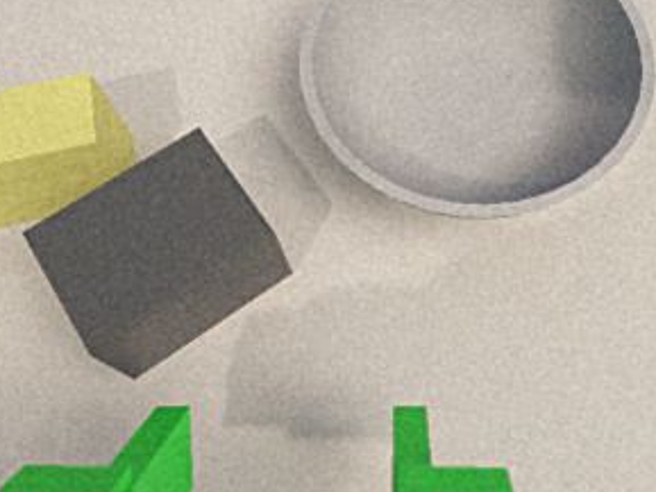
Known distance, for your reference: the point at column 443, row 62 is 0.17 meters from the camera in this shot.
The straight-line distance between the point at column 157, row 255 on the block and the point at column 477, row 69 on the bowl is 0.09 meters.
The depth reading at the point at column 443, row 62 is 0.17 meters.
